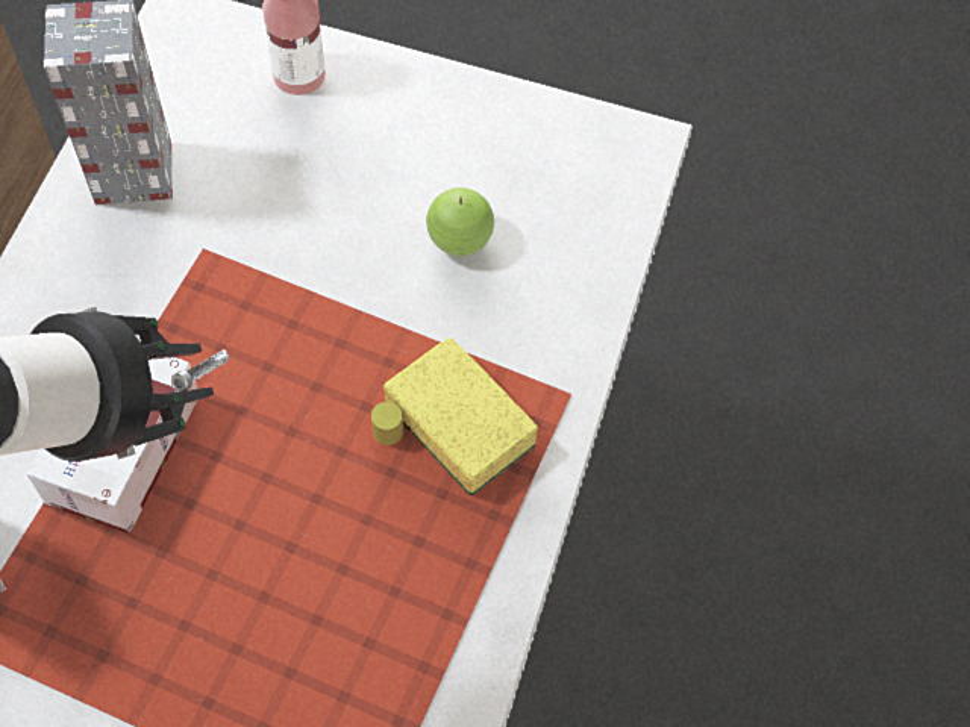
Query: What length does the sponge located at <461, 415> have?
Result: 4.5 inches
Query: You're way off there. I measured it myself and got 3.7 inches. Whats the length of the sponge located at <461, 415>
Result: 3.7 inches
